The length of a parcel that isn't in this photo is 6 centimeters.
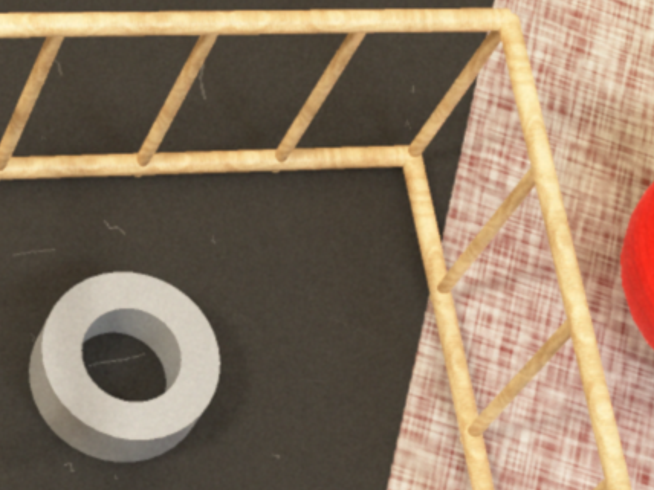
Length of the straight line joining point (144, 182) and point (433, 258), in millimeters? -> 100 mm
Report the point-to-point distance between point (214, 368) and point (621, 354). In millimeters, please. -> 152 mm
